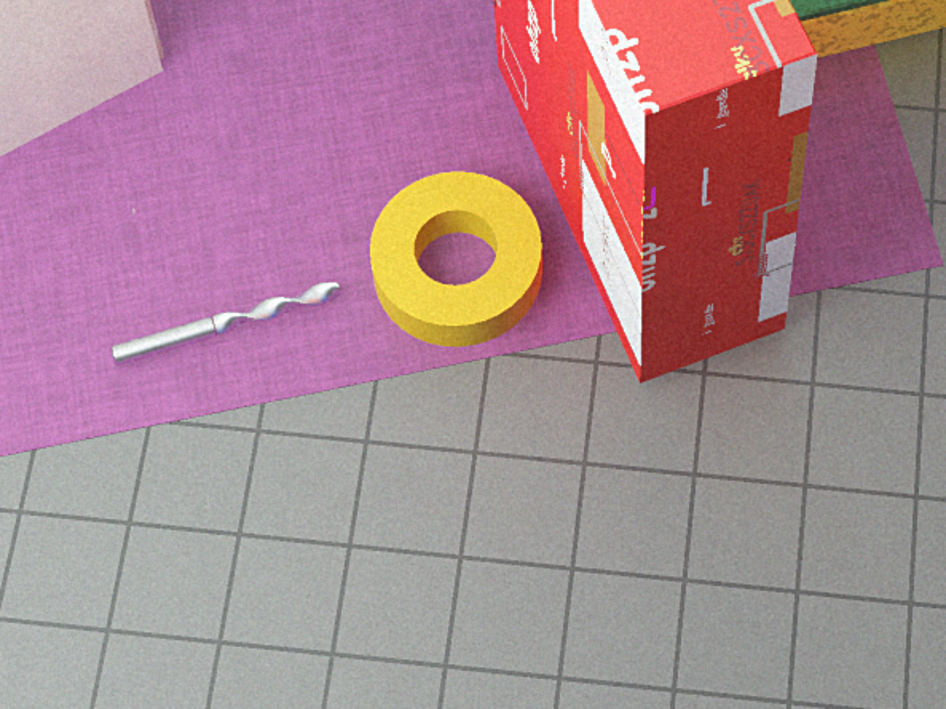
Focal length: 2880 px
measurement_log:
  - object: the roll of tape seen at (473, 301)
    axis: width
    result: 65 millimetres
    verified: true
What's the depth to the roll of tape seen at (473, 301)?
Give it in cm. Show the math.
Actual size ~ 6.5 cm (your figure)
Edges: (370, 258), (541, 258)
Size in the image = 541 - 370 = 171 px
Distance from the camera = focal length * actual size / size in the image = 2880 * 6.5 / 171 = 109.5 cm
